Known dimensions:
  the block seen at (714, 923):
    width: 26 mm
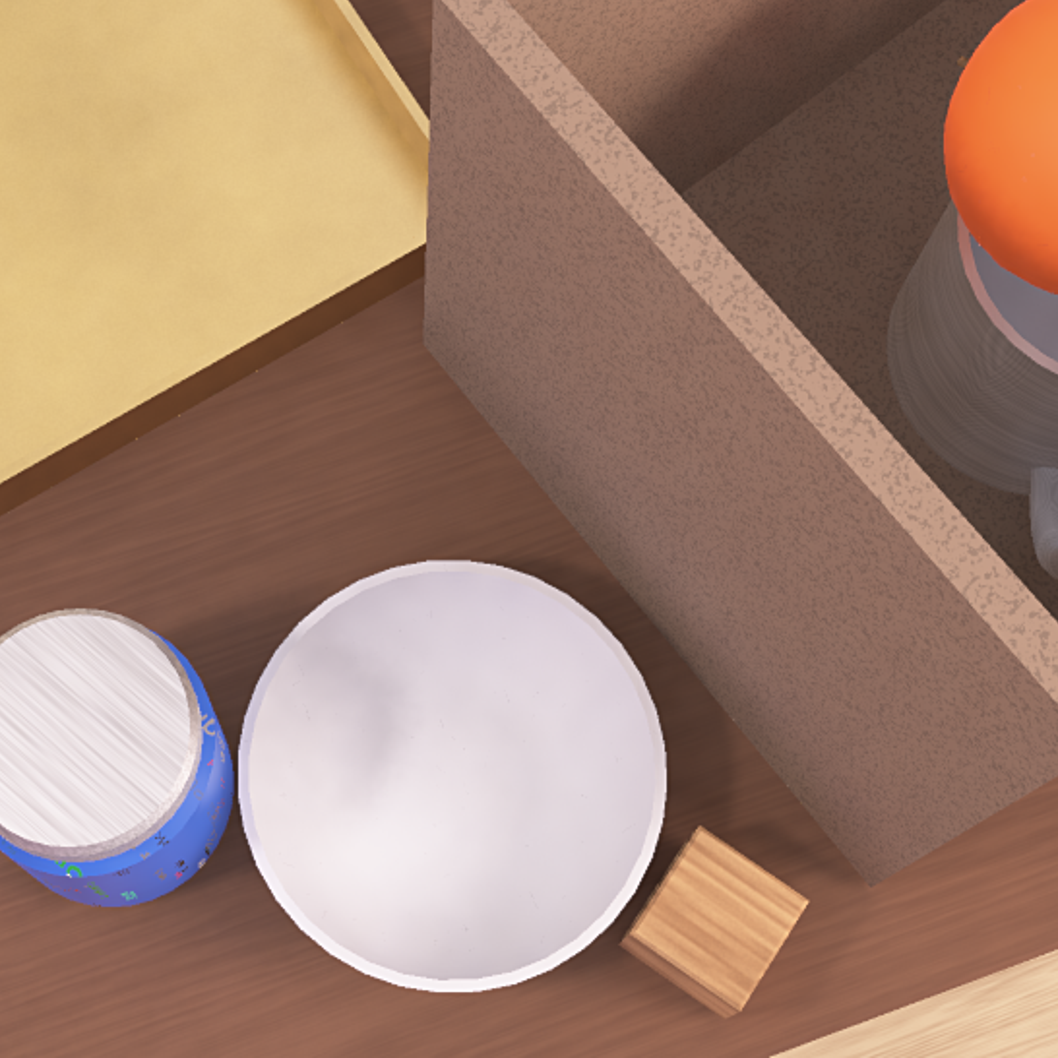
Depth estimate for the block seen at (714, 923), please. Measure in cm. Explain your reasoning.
Real size ≈ 2.6 cm, as given
Endpoints: (658, 886), (770, 961)
Size in the image = √((770 − 658)² + (961 − 886)²) = 135 px
Focal length ≈ 2310 px
Depth = focal length × real size ÷ size in the image = 2310 × 2.6 ÷ 135 = 44.5 cm
